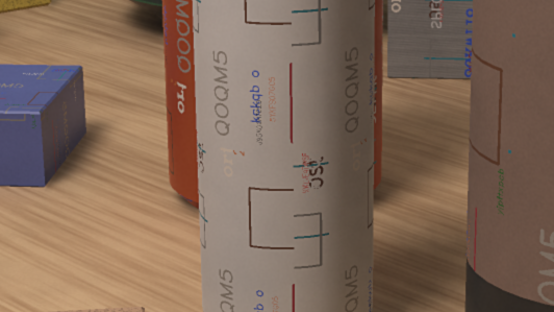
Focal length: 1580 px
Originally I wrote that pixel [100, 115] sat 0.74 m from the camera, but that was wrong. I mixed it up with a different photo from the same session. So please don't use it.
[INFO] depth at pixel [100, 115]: 0.71 m.
